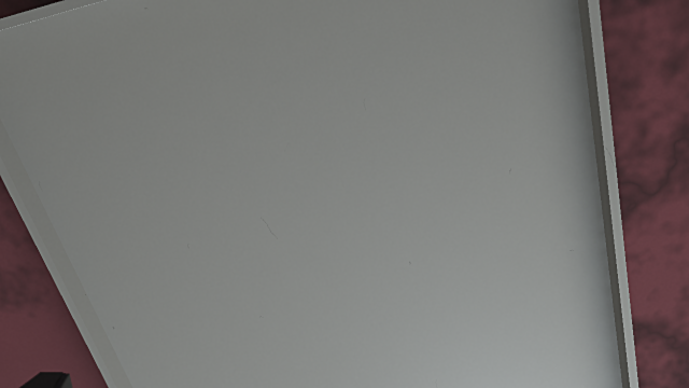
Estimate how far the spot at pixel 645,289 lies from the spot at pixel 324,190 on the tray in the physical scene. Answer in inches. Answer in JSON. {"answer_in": 5}
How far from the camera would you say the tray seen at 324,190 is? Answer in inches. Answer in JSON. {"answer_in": 8.6}
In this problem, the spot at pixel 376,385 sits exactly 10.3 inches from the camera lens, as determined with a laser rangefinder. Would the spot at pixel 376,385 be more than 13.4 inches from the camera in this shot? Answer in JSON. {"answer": false}
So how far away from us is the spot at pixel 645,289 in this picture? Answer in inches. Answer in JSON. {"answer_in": 9.6}
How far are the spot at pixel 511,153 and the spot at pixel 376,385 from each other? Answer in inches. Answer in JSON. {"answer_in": 4.5}
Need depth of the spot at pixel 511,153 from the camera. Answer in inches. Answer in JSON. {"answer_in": 8.7}
